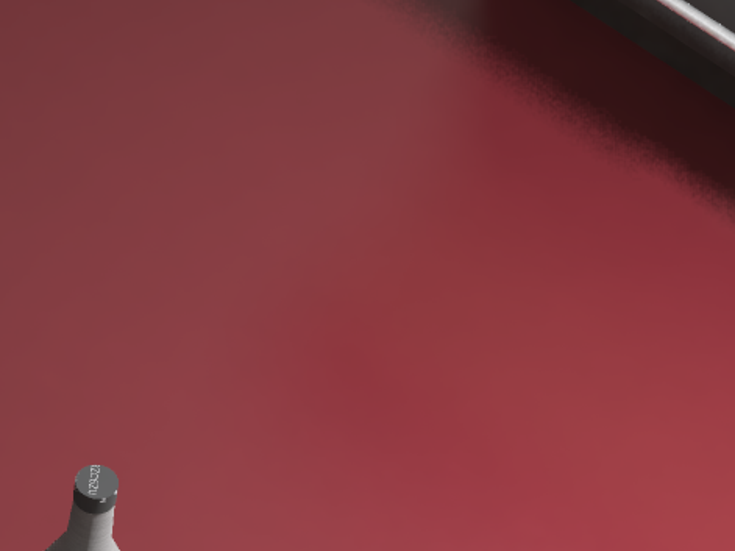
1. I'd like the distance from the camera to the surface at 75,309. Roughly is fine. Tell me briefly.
3.9 m, roughly.
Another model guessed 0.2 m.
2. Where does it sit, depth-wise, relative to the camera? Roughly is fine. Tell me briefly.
It's 3.9 m away.
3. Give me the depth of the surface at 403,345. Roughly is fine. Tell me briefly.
Approximately 3.9 m.
